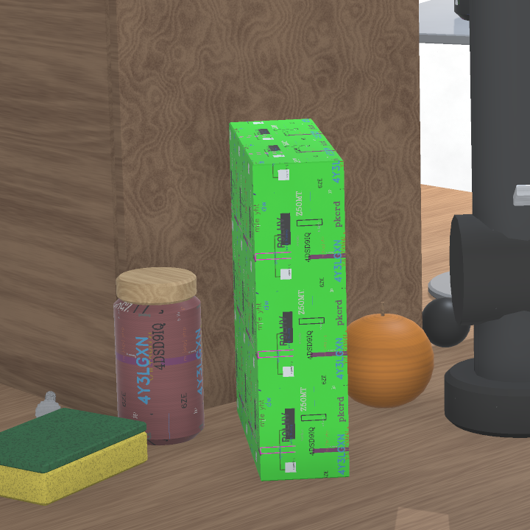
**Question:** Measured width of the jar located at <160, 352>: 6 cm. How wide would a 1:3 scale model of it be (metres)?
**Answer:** 0.02 meters

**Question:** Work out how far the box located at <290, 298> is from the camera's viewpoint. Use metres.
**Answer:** 1.62 meters

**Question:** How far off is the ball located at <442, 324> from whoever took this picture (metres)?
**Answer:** 1.94 meters

